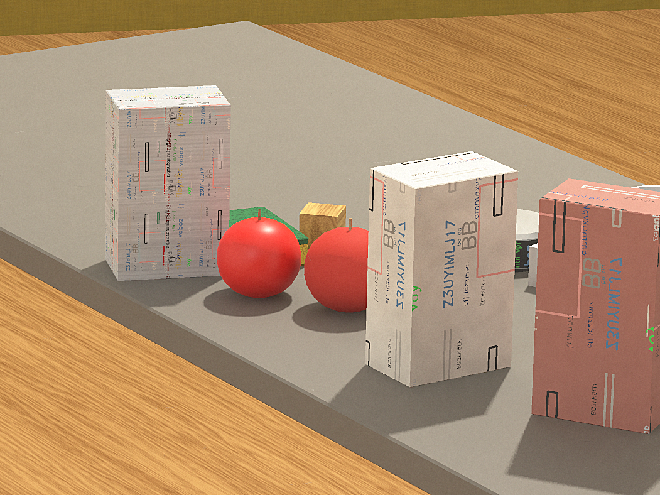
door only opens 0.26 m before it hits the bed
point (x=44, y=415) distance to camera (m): 5.1
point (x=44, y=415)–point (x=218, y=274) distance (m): 1.7
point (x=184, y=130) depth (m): 3.4
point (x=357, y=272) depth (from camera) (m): 3.4
